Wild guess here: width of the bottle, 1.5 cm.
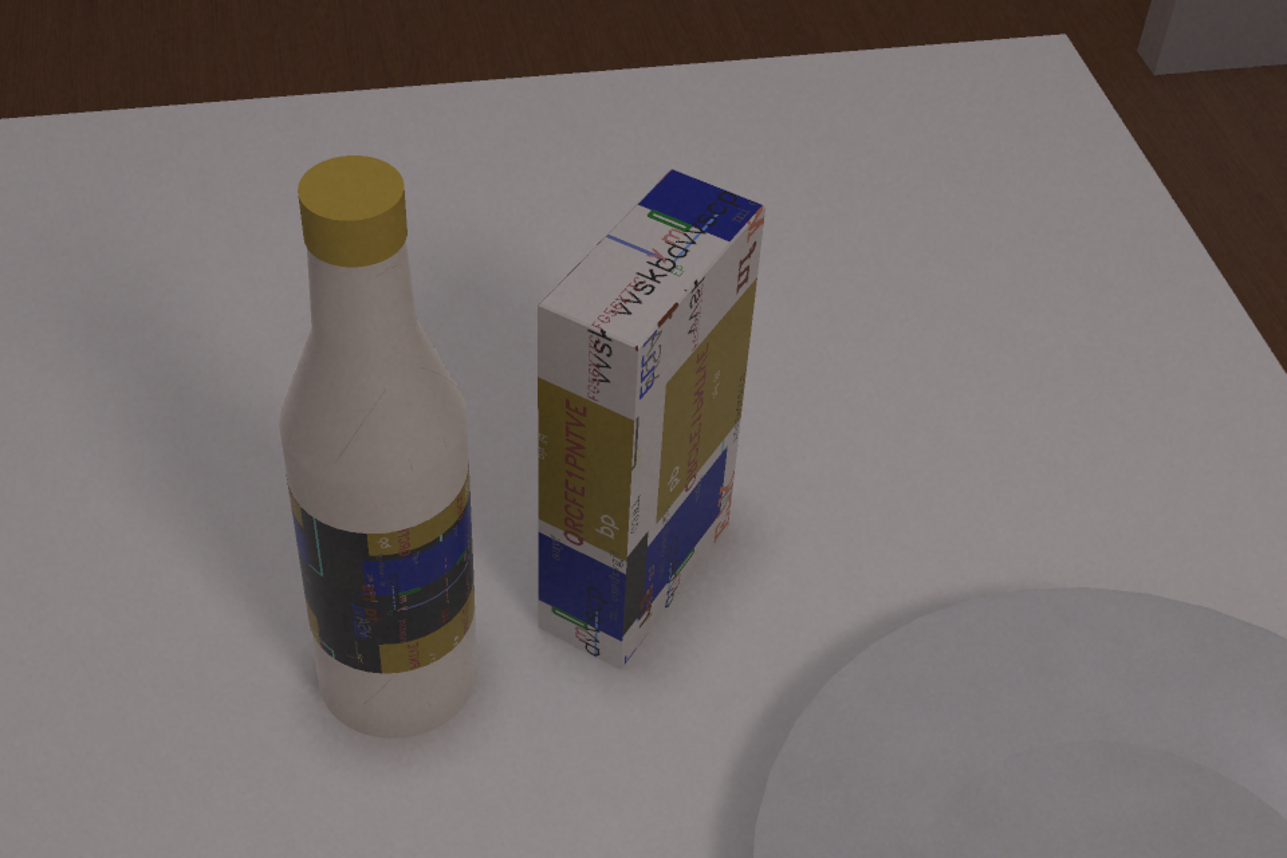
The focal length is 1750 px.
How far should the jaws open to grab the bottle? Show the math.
Distance ≈ 55.5 cm
Endpoints: (283, 452), (467, 441)
Size in pixels = √((467 − 283)² + (452 − 441)²) = 184 px
Actual size = distance × size in pixels ÷ focal length = 55.5 × 184 ÷ 1750 = 5.8 cm
